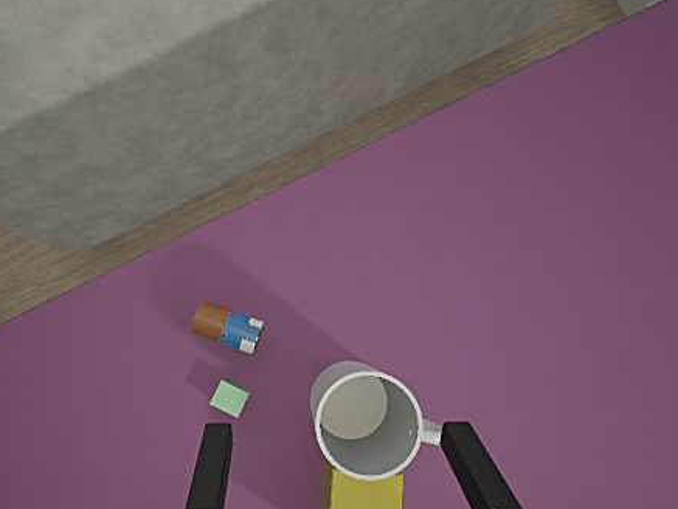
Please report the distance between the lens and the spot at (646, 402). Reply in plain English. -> Its depth is about 41.9 cm.
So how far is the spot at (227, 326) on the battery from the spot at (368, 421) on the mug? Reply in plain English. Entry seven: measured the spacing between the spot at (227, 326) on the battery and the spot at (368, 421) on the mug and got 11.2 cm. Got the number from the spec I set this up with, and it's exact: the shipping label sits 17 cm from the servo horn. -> That's given as 11.2 cm.
